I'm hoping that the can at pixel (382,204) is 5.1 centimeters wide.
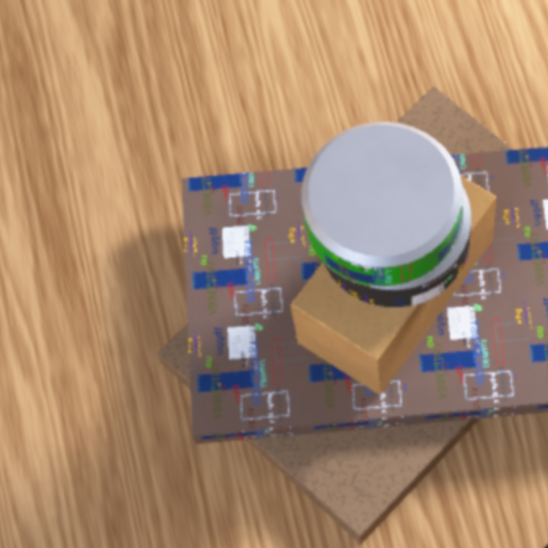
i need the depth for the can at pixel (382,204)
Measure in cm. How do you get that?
Actual span ≈ 8.3 cm
Edge pixels: (303, 204), (461, 204)
Apparent span = 461 - 303 = 158 px
Focal length ≈ 1600 px
Distance = focal length × actual span / apparent span = 1600 × 8.3 / 158 = 84.1 cm
